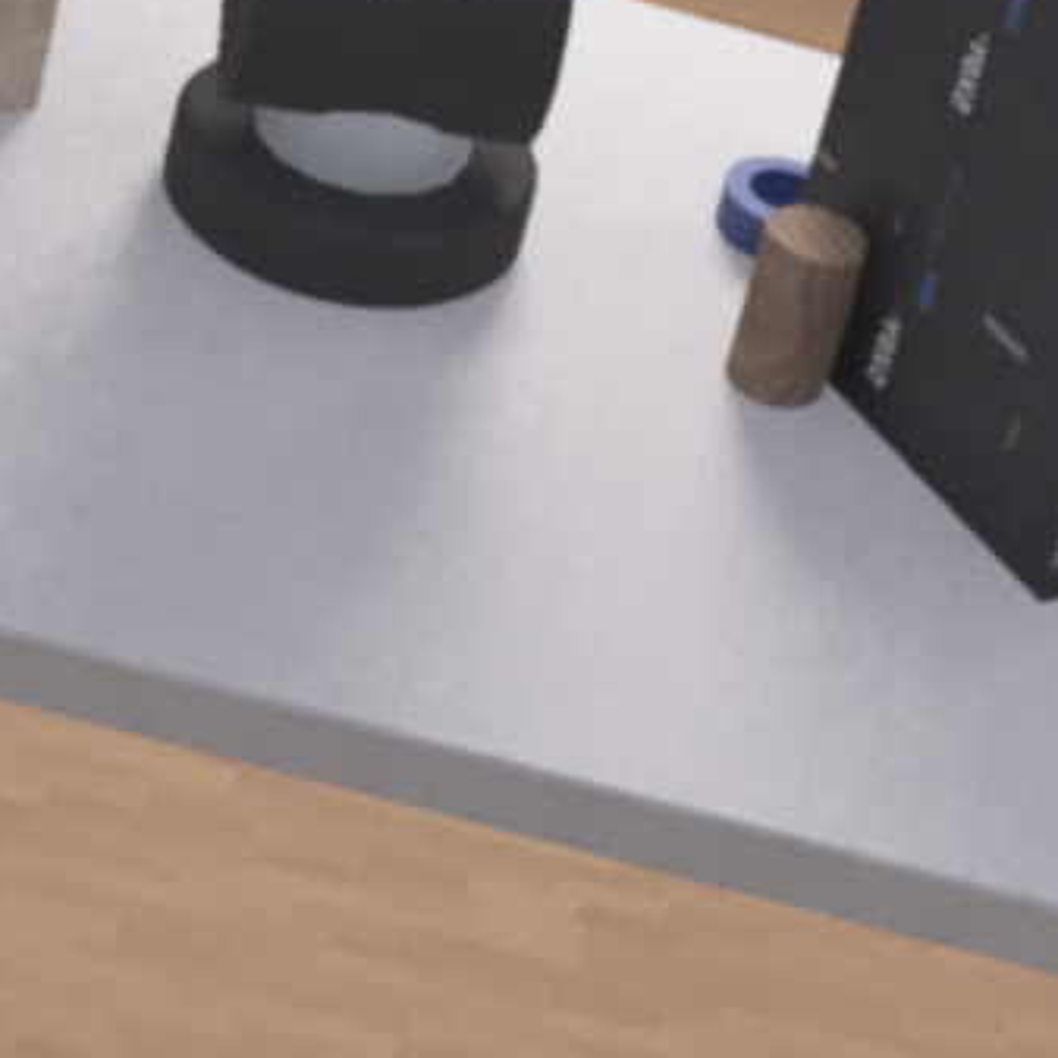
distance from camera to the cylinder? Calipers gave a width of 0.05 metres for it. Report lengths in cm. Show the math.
Real size ≈ 5.0 cm (given)
Edges: (745, 292), (841, 321)
Size in the image = √((841 - 745)² + (321 - 292)²) = 100 px
Focal length ≈ 5480 px
Distance = focal length × real size / size in the image = 5480 × 5.0 / 100 = 274.0 cm
